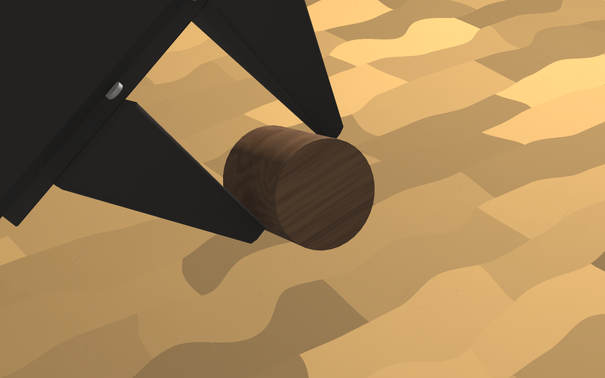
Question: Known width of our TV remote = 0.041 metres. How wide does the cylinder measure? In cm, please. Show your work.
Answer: Distance ≈ 27.9 cm
Opposite edges: (281, 236), (315, 134)
Apparent size = √((315 − 281)² + (236 − 134)²) = 108 px
Focal length ≈ 1000 px
Actual size = distance × apparent size ÷ focal length = 27.9 × 108 ÷ 1000 = 3.0 cm
